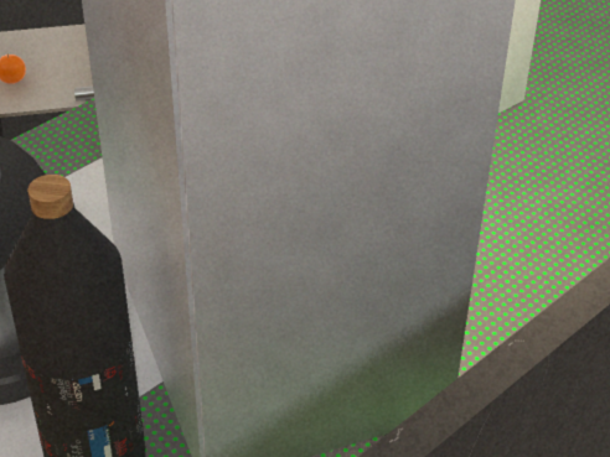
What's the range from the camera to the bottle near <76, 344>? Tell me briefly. 88.5 centimetres, roughly.
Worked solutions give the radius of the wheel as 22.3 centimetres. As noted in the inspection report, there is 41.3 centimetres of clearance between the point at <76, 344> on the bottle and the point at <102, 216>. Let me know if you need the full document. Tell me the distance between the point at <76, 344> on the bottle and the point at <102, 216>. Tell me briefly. Using the given value, 41.3 centimetres.
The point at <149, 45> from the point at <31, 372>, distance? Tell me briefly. Straight line: 29.2 centimetres.
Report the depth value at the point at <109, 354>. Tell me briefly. 91.2 centimetres from the camera.
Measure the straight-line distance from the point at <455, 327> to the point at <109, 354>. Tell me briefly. It comes to 29.2 centimetres.
